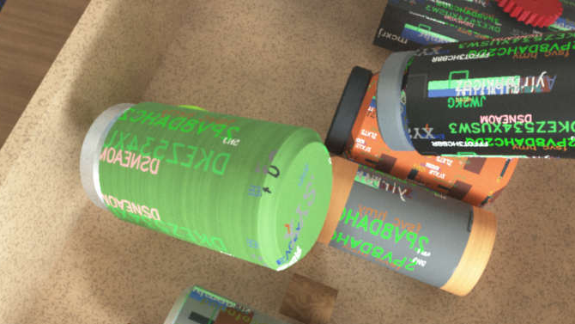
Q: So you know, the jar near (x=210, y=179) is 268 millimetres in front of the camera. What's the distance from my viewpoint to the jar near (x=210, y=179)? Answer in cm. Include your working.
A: Distance from the camera ≈ 26.8 cm (given)
No estimate is needed, so the answer is 26.8 cm.
